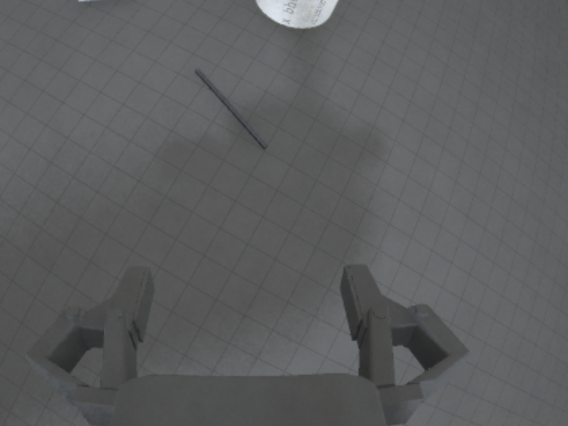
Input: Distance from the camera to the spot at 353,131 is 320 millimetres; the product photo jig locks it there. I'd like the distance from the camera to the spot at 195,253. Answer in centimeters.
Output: 27.4 cm
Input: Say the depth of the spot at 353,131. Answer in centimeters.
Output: 32 cm
